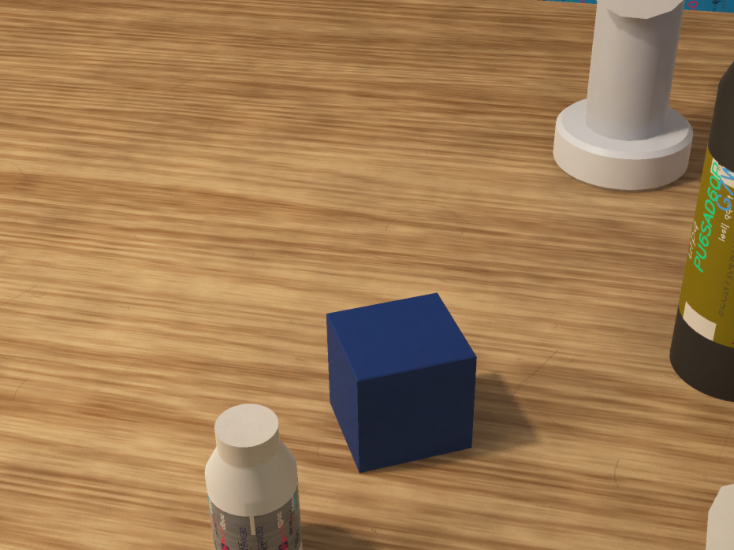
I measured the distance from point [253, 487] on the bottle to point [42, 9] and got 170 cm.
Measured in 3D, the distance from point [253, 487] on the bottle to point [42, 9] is 170 cm.
